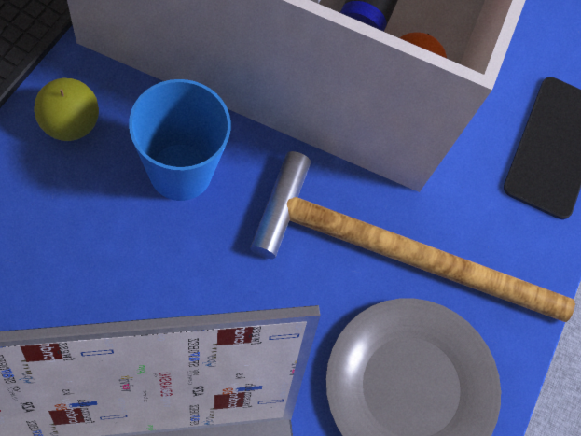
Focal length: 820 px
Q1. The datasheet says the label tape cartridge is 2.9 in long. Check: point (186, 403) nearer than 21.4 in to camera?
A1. no

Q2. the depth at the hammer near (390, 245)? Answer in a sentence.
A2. Seen from the camera, the hammer near (390, 245) lies at a depth of 32.1 in.

